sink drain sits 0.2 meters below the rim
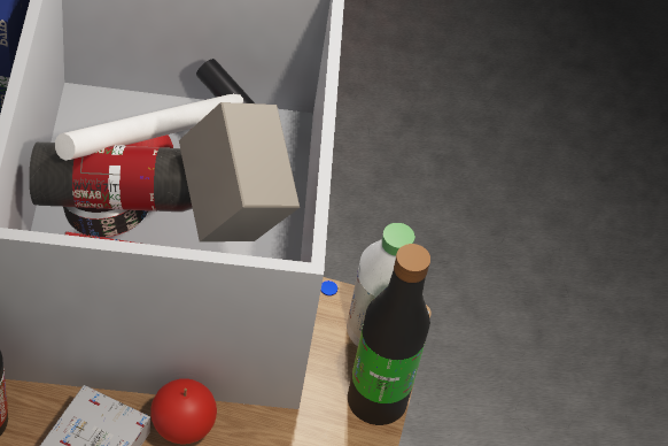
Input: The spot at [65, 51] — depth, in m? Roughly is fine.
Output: 1.7 meters
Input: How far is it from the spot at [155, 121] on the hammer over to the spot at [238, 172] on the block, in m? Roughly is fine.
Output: 0.2 meters
